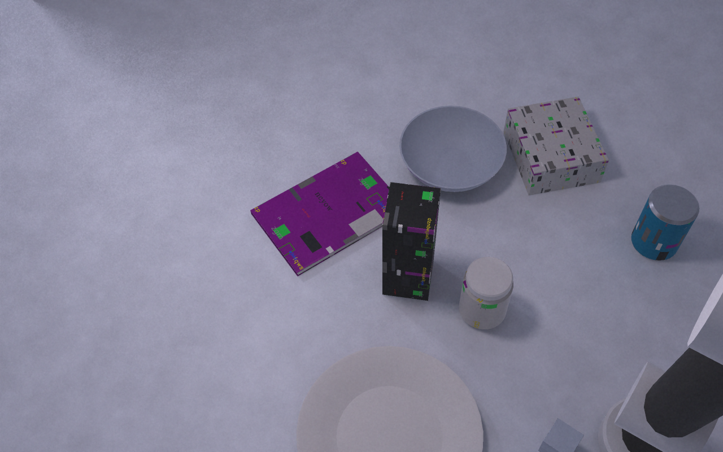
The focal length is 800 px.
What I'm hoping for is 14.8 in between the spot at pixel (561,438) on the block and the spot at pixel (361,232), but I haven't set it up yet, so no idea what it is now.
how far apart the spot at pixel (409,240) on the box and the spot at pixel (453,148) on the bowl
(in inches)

13.7

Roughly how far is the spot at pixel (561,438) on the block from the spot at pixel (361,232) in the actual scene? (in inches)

17.5

